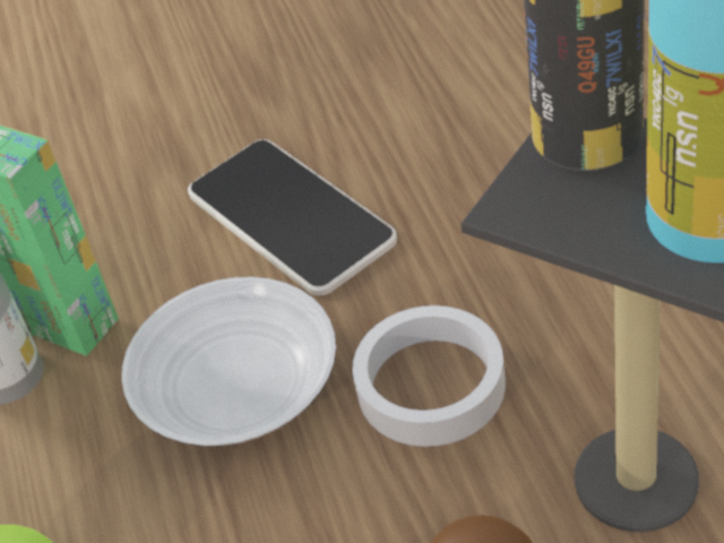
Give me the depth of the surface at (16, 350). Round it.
0.91 meters.
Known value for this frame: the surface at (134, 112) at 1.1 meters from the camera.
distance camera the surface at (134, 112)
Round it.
1.1 meters.
